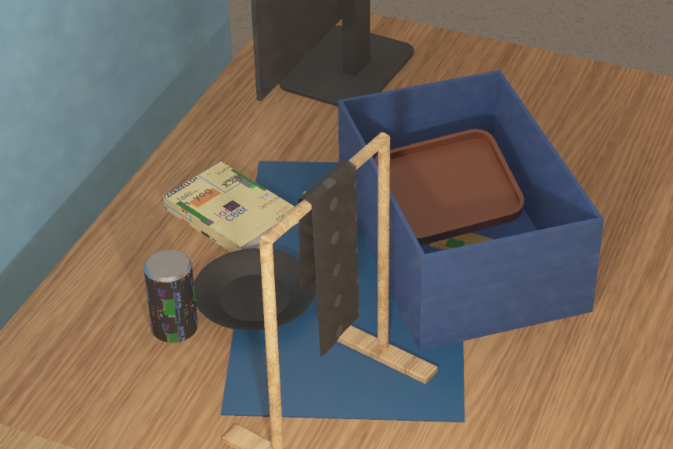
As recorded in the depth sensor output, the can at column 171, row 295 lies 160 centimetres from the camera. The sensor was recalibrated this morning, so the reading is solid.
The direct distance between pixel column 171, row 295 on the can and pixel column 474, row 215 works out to 35 centimetres.
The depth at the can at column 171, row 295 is 160 centimetres.
